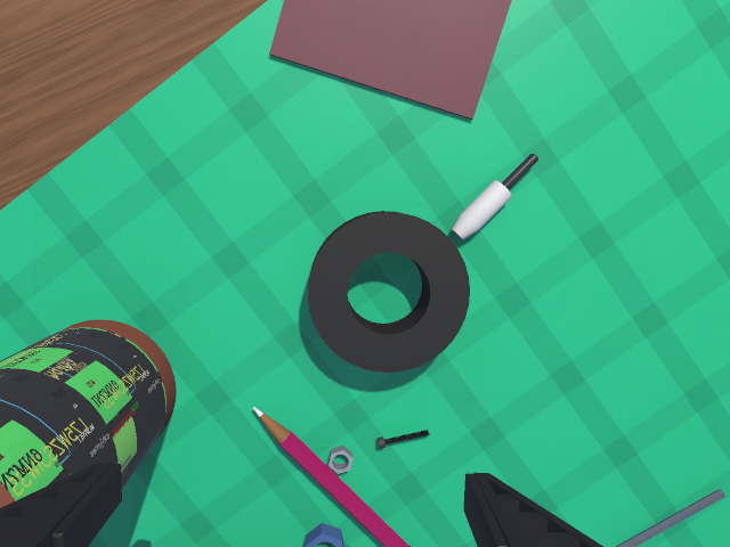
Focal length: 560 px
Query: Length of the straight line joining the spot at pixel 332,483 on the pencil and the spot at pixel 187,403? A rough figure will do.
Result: 7 cm
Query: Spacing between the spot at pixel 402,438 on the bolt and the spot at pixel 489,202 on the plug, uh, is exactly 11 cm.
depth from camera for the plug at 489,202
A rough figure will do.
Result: 23 cm
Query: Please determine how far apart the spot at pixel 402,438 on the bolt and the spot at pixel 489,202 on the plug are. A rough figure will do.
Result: 11 cm
